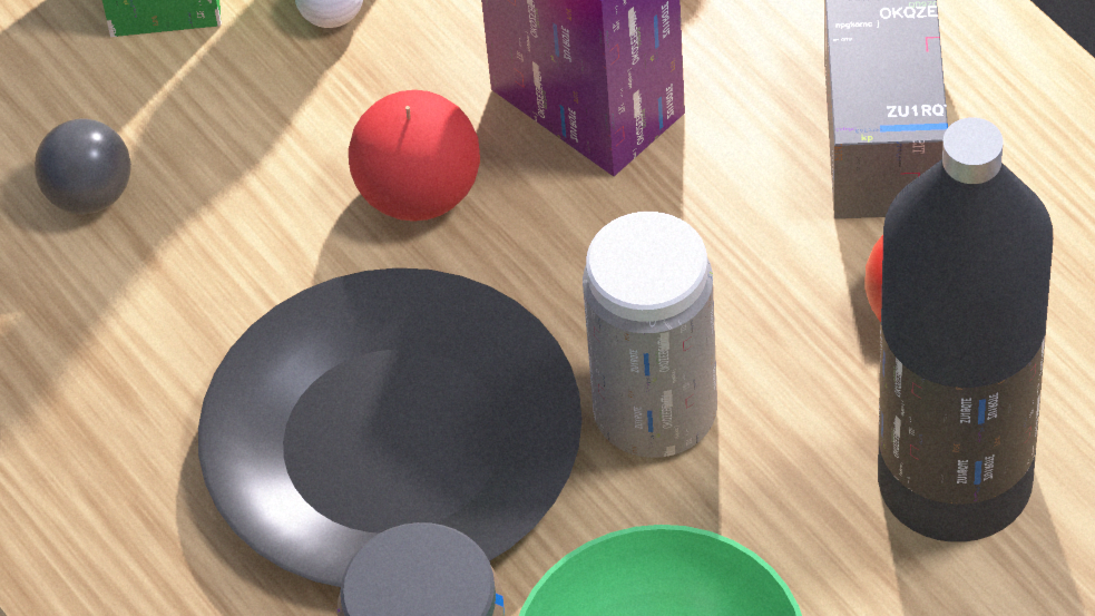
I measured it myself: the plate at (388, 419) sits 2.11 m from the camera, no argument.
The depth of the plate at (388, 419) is 2.11 m.
